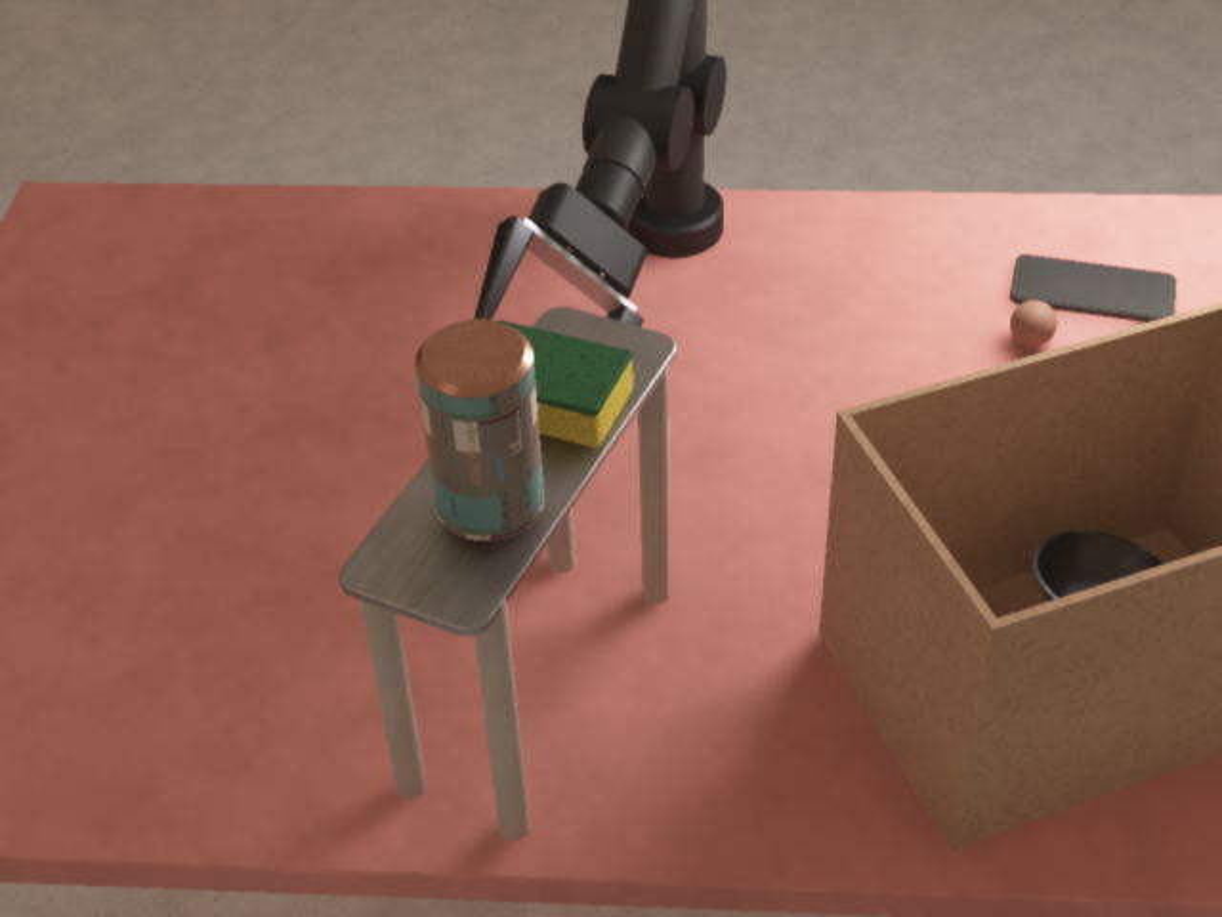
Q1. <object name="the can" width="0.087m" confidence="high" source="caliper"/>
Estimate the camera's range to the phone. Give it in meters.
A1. That's 2.154m.

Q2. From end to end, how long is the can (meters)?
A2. 0.184m end to end.

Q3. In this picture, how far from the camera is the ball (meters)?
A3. The camera is 2.055m from the ball.

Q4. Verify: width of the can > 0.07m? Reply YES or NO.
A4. YES

